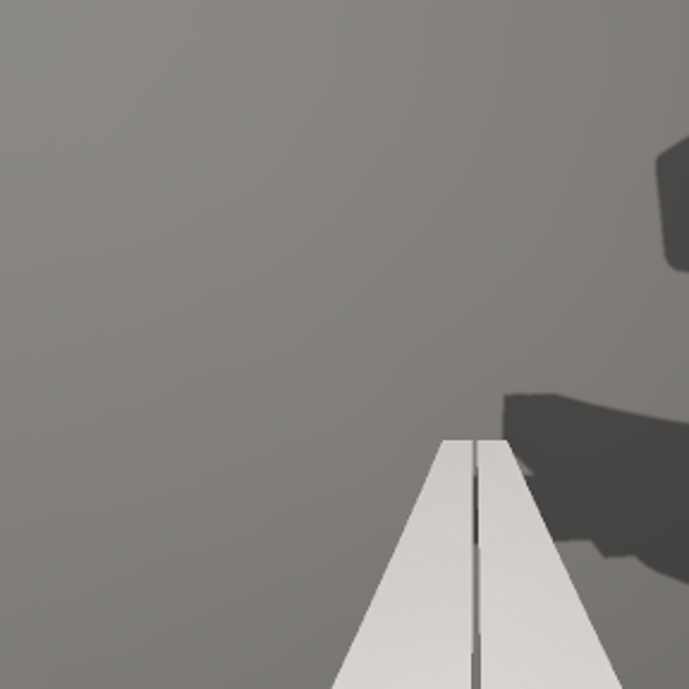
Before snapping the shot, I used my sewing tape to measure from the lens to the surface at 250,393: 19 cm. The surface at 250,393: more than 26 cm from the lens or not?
No

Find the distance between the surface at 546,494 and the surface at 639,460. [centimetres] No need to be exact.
3

